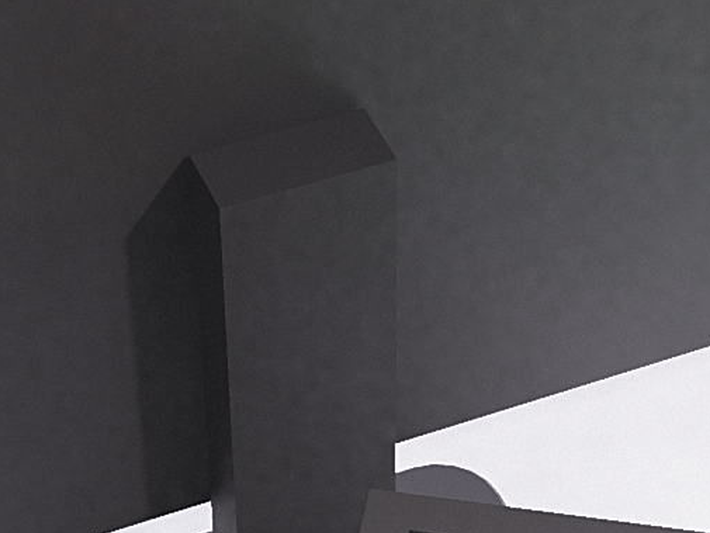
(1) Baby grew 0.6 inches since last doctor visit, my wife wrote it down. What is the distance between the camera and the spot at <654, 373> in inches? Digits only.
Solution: 44.5
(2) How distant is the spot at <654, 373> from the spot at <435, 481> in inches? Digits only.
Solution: 4.5
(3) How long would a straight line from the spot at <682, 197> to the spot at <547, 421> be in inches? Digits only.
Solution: 8.9
